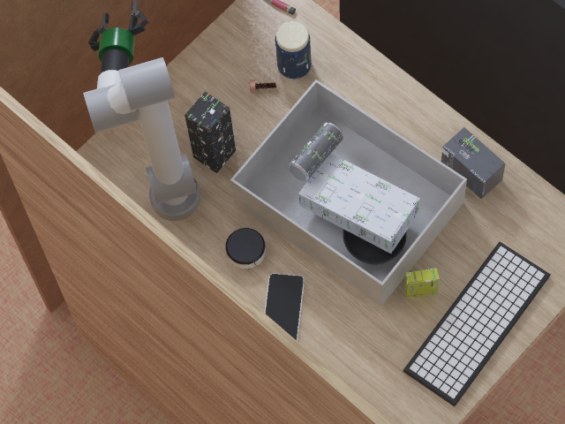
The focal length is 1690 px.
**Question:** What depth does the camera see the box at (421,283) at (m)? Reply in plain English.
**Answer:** 3.52 m, roughly.

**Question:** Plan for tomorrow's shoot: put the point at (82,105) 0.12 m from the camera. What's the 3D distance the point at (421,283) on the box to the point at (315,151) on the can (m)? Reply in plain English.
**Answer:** It's about 0.36 m.

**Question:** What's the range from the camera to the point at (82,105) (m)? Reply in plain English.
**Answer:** It's roughly 3.96 m from the lens.

